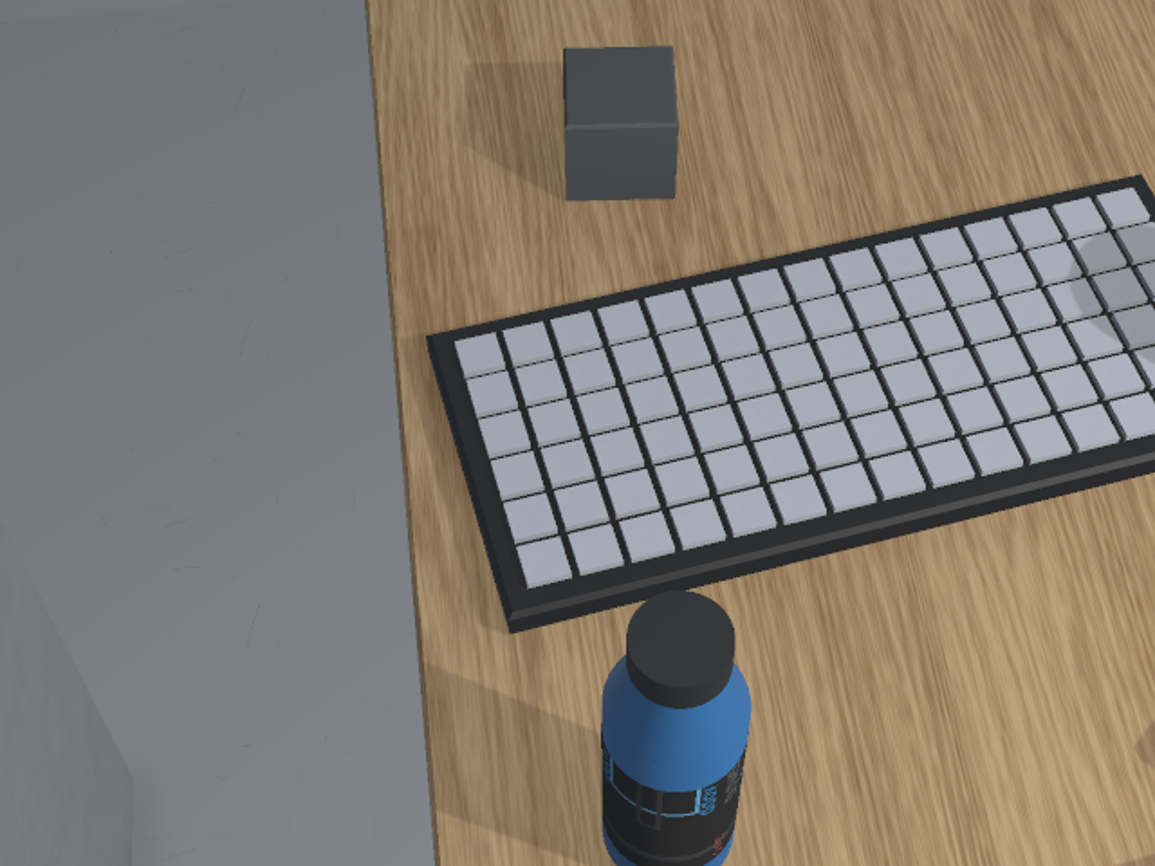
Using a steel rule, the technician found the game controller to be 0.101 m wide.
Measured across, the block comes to 0.044 m.
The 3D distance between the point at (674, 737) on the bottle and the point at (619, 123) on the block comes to 0.3 m.
